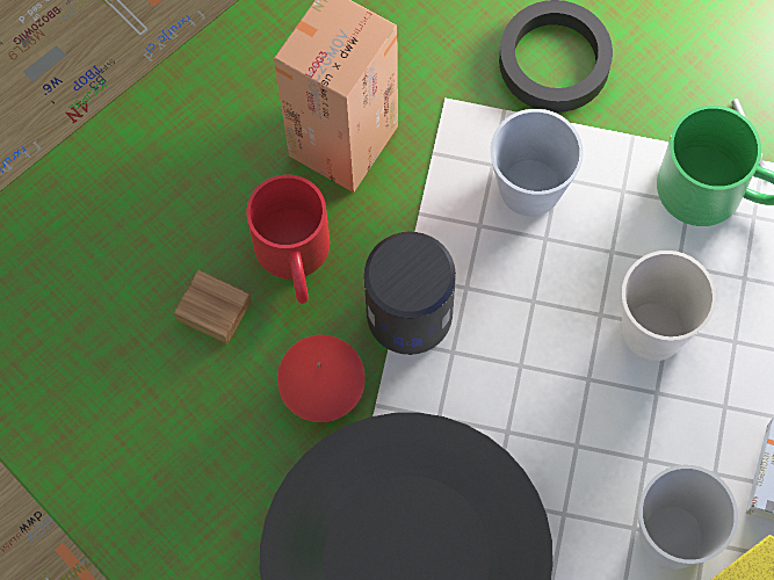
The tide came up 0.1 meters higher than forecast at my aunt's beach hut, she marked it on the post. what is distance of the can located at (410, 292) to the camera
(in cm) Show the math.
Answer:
Real size ≈ 7.1 cm
Edge pixels: (366, 293), (454, 293)
Apparent size = 454 − 366 = 88 px
Focal length ≈ 1780 px
Distance from the camera = focal length × real size ÷ apparent size = 1780 × 7.1 ÷ 88 = 143.6 cm
